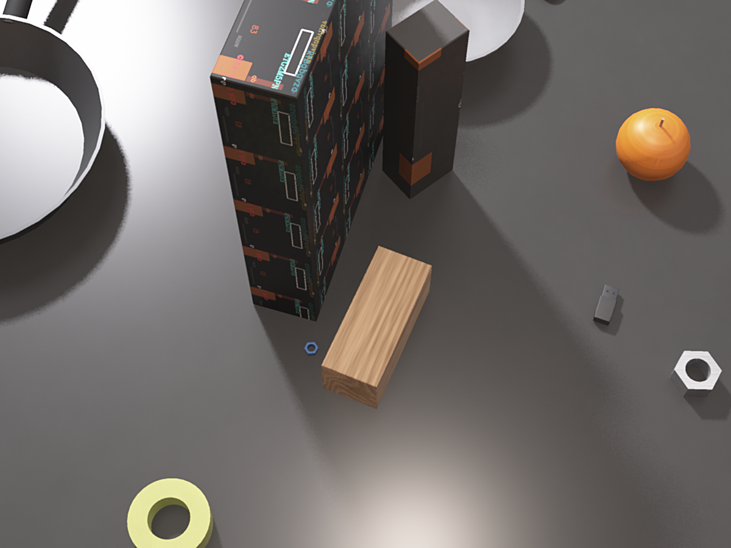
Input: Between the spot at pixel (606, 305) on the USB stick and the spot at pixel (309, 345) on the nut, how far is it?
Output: Approximately 24.4 centimeters.
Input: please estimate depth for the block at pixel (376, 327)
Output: 91.9 centimeters from the camera.
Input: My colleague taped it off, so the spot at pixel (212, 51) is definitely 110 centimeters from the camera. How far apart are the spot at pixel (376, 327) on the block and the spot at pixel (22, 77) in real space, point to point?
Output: I get 42.1 centimeters.
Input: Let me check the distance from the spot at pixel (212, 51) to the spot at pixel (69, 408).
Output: It comes to 36.3 centimeters.
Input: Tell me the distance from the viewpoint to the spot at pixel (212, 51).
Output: From what you told me, 110 centimeters.
